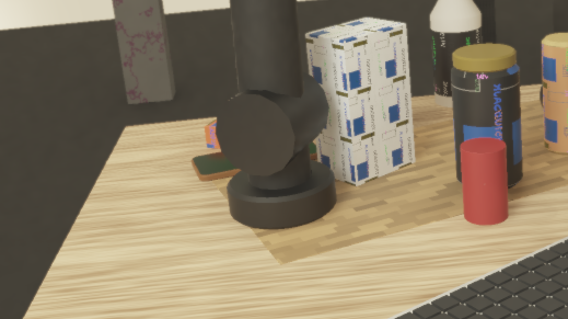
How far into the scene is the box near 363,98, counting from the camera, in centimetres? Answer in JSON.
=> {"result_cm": 96.8}
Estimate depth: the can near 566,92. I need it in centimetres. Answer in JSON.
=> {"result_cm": 99.6}
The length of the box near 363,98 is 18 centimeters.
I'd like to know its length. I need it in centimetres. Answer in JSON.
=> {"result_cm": 18}
